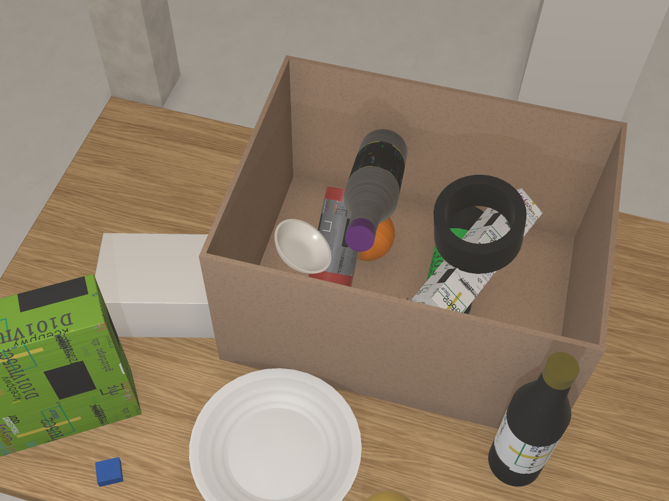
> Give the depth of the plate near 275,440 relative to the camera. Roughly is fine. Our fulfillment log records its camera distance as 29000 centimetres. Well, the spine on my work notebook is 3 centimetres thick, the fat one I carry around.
I think there's been a mix-up: it looks like 98 centimetres, not 29000 centimetres.
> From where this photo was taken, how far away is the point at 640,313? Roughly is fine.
108 centimetres
